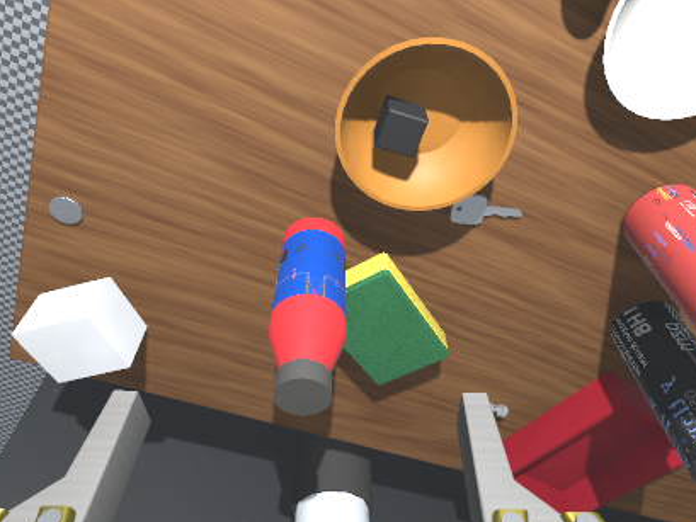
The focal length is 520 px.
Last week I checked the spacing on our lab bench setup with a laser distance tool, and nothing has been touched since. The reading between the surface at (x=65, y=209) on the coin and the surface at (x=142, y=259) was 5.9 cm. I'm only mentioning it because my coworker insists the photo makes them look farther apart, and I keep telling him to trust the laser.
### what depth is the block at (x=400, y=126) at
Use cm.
Depth: 28.9 cm.

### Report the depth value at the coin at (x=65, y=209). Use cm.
35.3 cm.

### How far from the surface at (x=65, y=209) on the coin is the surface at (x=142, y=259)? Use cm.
The stated value is 5.9 cm.

